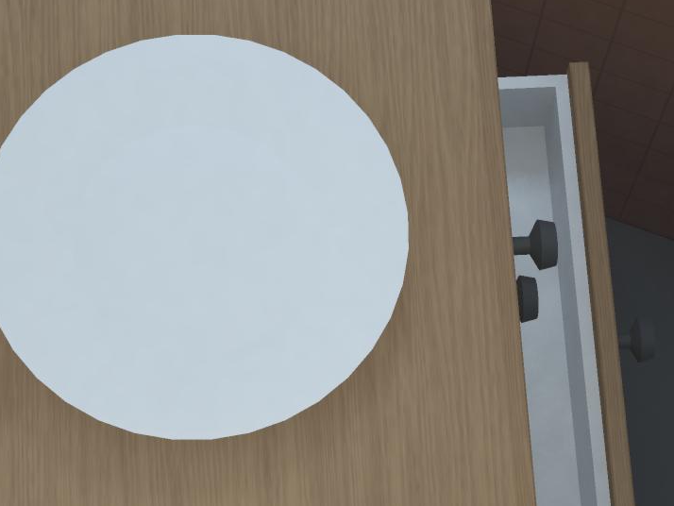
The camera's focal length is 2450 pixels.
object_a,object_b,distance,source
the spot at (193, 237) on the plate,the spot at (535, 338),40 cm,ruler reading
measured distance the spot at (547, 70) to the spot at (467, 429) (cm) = 73
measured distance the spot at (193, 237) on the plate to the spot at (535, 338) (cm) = 40
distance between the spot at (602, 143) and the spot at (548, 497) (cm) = 54
